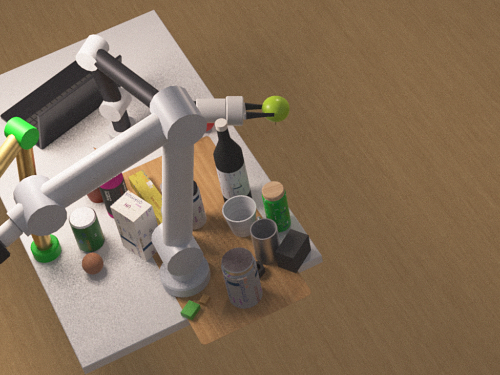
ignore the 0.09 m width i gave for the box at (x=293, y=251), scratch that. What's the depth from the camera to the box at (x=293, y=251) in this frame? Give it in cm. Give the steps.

Actual size ≈ 7.5 cm
Edge pixels: (281, 243), (305, 258)
Size in pixels = √((305 − 281)² + (258 − 243)²) = 28 px
Focal length ≈ 1360 px
Depth = focal length × actual size ÷ size in pixels = 1360 × 7.5 ÷ 28 = 364.3 cm
